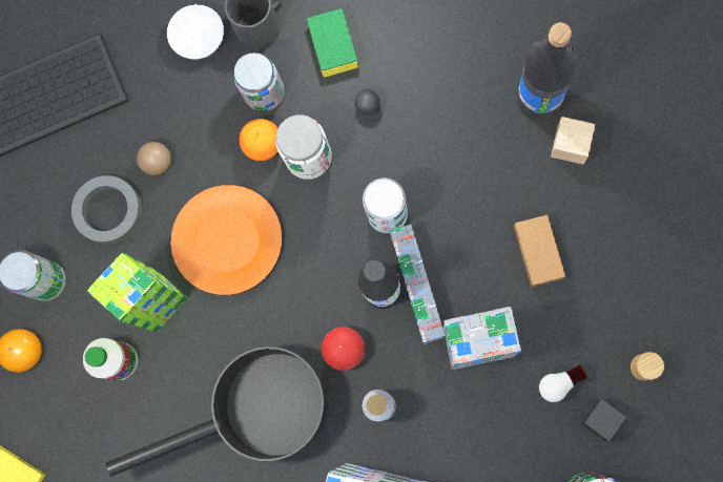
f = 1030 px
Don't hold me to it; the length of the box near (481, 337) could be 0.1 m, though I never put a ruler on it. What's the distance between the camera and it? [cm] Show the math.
Real size ≈ 10.4 cm
Edges: (446, 345), (516, 330)
Size in the image = sqrt((516 - 446)^2 + (345 - 330)^2) = 72 px
Depth = focal length * real size / size in the image = 1030 * 10.4 / 72 = 148.8 cm
